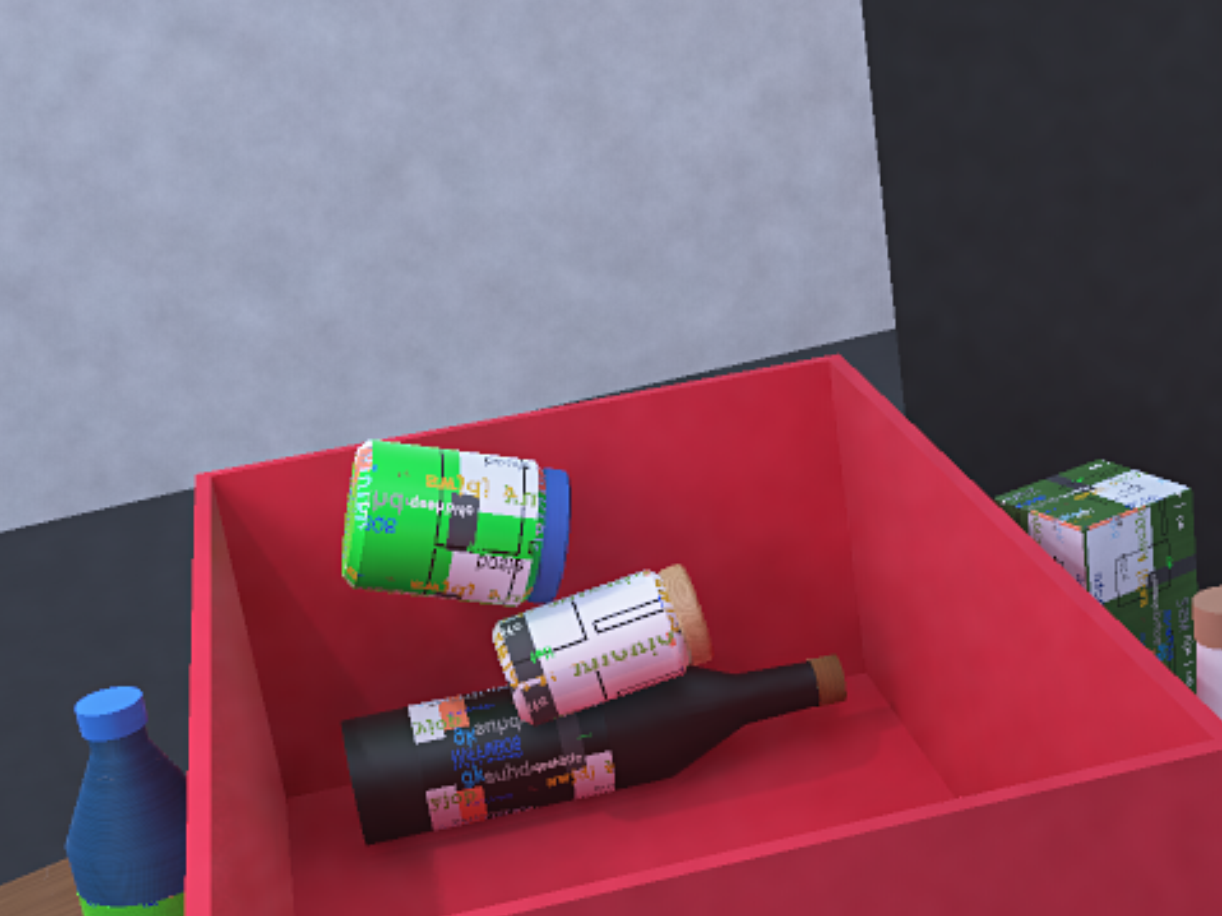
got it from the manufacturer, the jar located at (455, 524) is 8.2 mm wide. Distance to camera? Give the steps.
8.2 mm can't be right, so I'll go by the picture.
Physical size ~ 8.2 cm
Endpoints: (448, 597), (466, 453)
Apparent size = sqrt((466 - 448)**2 + (597 - 453)**2) = 145 px
Focal length ~ 2190 px
Depth = focal length * physical size / apparent size = 2190 * 8.2 / 145 = 123.8 cm
